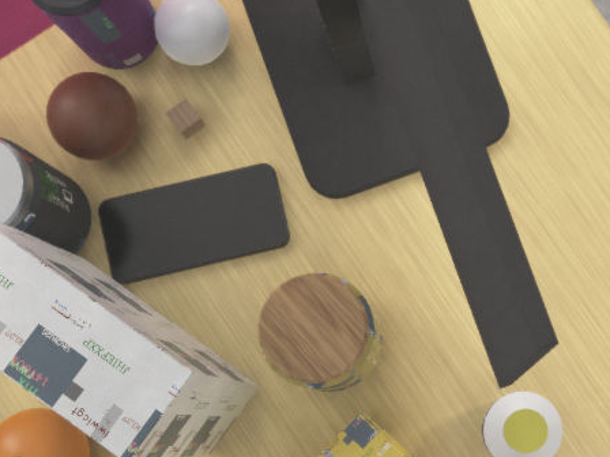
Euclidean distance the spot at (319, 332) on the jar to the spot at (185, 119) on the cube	9in
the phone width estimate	3in
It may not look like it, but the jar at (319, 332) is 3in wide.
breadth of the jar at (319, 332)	3in
